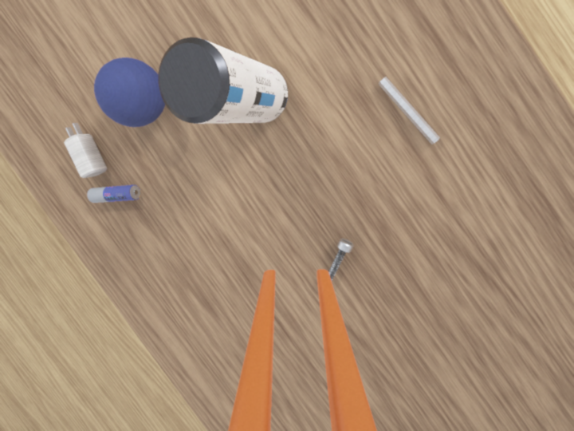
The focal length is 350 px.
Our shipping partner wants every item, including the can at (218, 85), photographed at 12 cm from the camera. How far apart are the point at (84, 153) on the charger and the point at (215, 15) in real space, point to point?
21.6 cm.
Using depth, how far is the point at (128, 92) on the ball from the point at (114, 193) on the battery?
13.8 cm.
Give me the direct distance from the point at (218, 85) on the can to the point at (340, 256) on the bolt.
20.8 cm.
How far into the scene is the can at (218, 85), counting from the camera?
21.8 cm.
